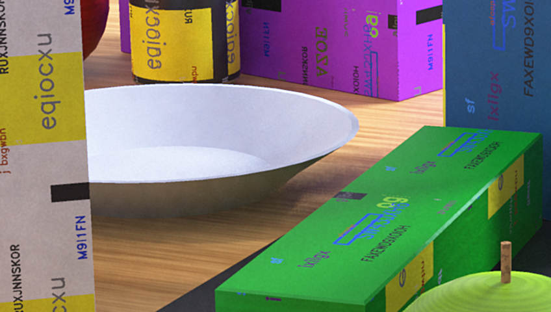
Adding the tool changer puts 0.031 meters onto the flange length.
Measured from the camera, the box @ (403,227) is 0.66 meters away.
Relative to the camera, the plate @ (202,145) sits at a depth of 0.9 meters.
